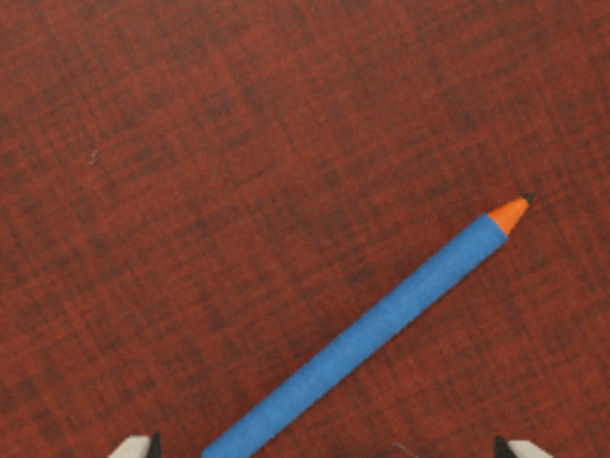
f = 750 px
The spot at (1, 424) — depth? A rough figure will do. Maybe 0.18 m.
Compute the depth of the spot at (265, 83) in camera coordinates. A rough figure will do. 0.17 m.
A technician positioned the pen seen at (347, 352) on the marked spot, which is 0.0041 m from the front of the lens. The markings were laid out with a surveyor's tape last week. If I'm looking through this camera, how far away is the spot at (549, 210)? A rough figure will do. Roughly 0.18 m.
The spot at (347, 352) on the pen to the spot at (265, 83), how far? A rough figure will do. About 0.06 m apart.
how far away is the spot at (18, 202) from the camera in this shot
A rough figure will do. I'd say 0.17 m.
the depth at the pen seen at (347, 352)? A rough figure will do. It looks closer to 0.17 m, so I'd double-check that 0.0041 m.
